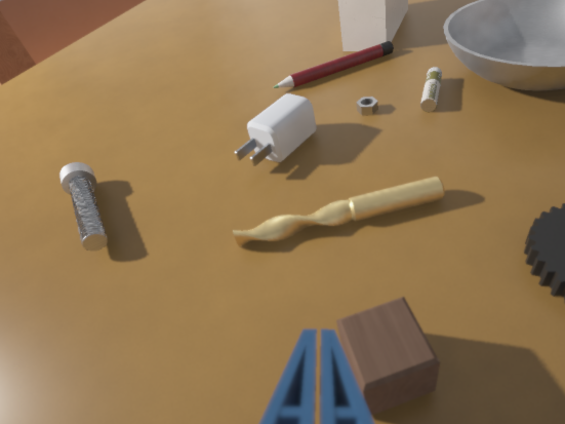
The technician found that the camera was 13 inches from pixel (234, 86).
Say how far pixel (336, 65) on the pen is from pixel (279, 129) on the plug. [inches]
5 inches
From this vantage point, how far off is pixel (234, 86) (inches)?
13 inches
